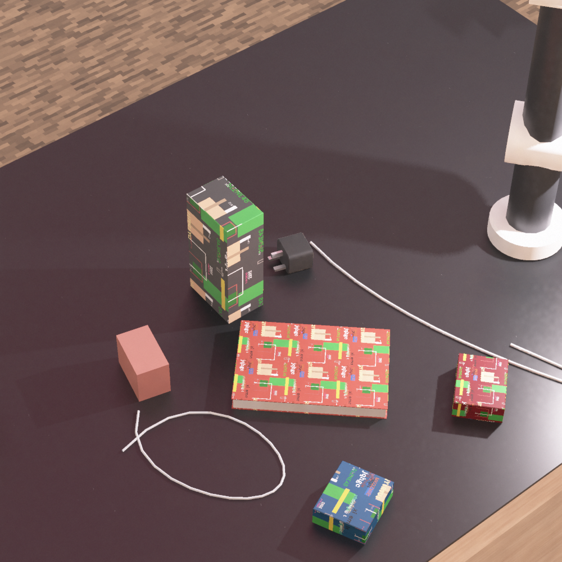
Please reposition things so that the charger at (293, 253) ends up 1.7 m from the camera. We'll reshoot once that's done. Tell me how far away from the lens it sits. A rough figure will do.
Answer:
Roughly 2.1 m
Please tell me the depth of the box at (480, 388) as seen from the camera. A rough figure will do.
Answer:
Roughly 2 m
